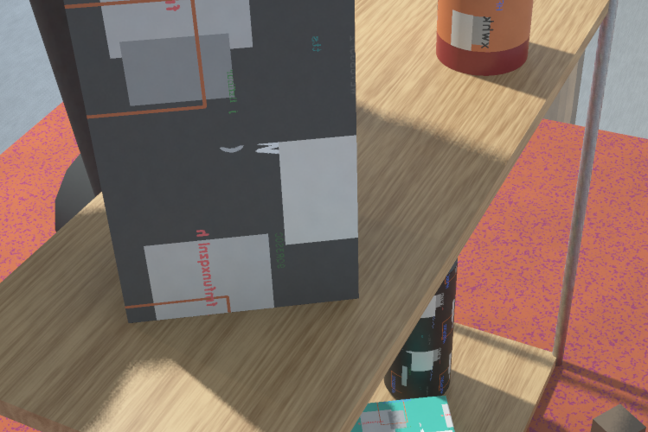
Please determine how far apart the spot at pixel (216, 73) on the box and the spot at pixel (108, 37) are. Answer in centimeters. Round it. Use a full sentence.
A straight line from the spot at pixel (216, 73) on the box to the spot at pixel (108, 37) would be 4 cm long.
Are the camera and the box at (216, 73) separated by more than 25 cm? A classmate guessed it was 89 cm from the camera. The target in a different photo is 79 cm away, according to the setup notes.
Yes
